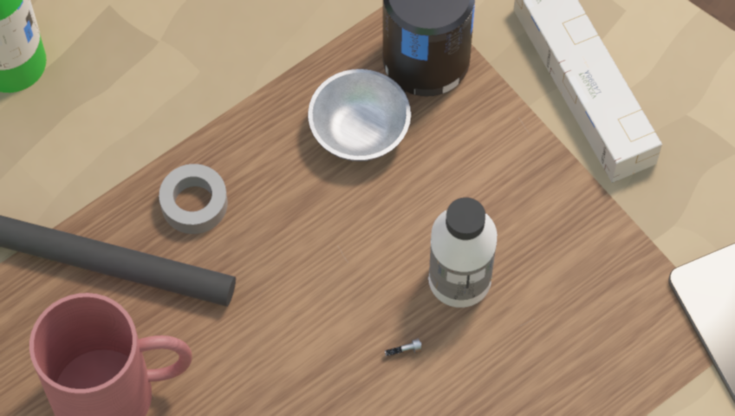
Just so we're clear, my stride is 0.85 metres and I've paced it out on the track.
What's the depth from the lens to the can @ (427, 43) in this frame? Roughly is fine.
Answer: Approximately 1.6 metres.
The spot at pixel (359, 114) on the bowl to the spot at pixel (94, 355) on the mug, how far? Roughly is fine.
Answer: It's about 0.3 metres.
